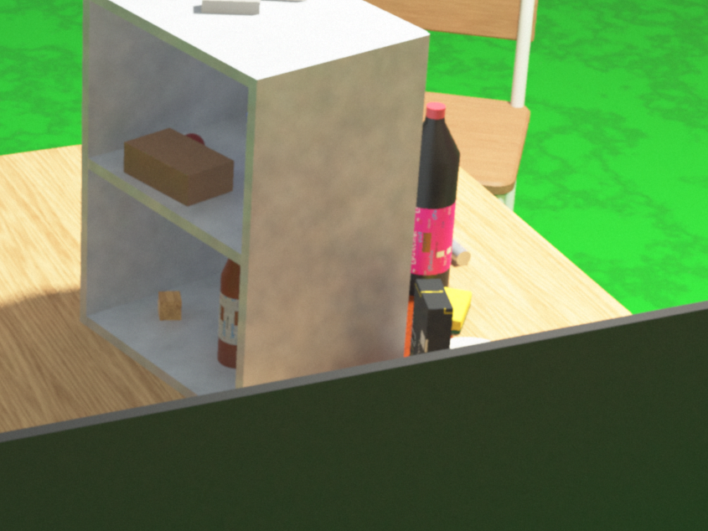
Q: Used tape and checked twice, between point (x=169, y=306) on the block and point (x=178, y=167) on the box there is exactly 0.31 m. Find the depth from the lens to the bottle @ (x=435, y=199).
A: 3.58 m
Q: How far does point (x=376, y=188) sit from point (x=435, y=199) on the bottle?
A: 0.36 m
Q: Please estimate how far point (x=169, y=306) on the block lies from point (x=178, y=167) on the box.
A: 0.31 m
